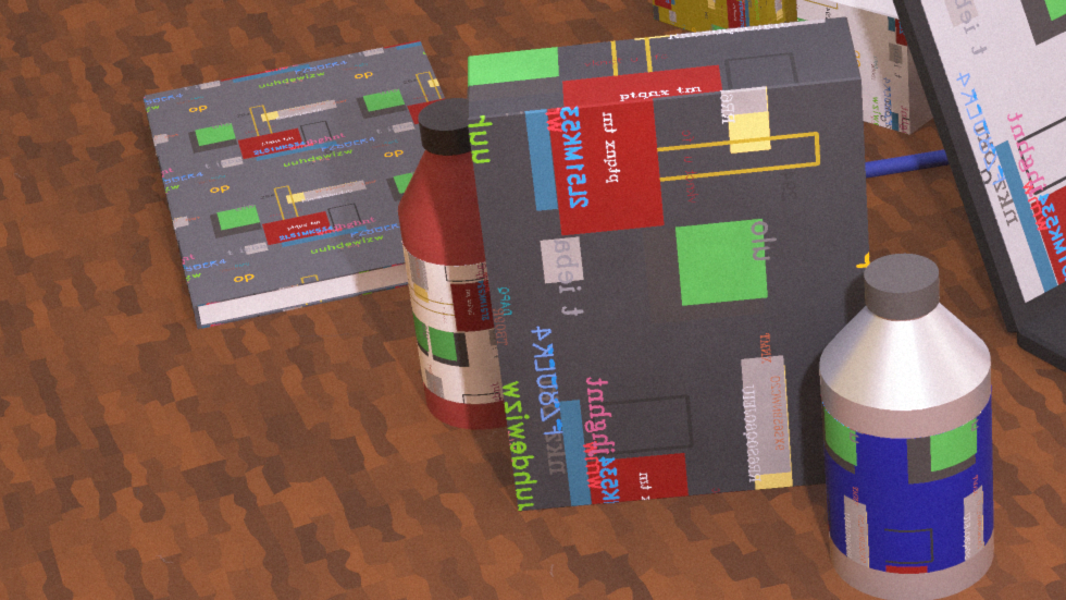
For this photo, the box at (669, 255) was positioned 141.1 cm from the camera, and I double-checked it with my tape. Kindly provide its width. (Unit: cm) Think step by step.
Depth ≈ 141.1 cm (from the question)
Edges: (490, 286), (869, 246)
Apparent size = sqrt((869 - 490)^2 + (286 - 246)^2) = 381 px
Focal length ≈ 2910 px
Real size = depth * apparent size / focal length = 141.1 * 381 / 2910 = 18.5 cm
